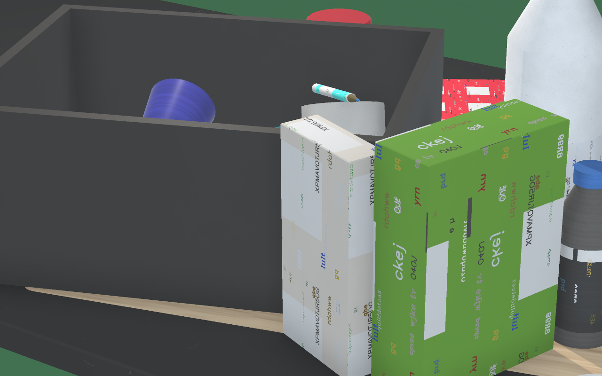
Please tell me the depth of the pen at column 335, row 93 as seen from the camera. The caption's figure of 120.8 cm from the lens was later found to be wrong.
Estimated at 146.4 cm.

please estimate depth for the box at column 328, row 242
Maybe 120 cm.

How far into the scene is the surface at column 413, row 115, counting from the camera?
Maybe 133.8 cm.

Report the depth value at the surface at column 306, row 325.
Its depth is about 126 cm.

